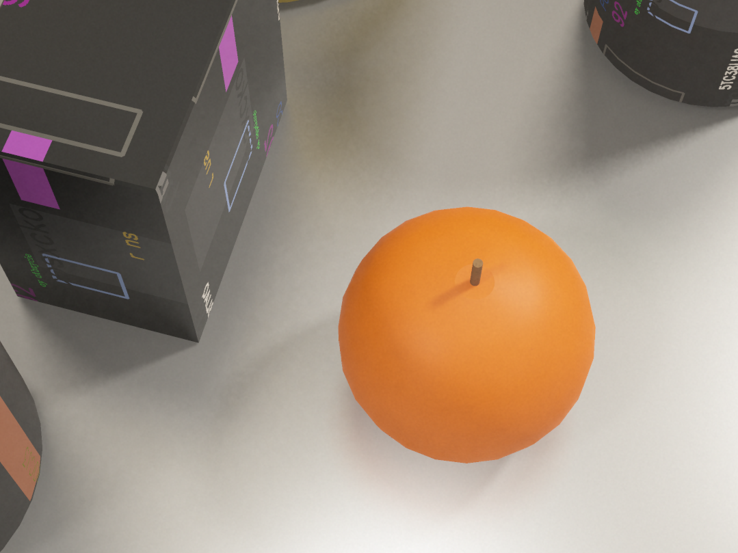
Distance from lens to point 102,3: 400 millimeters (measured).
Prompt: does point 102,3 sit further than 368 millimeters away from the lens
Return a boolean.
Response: true

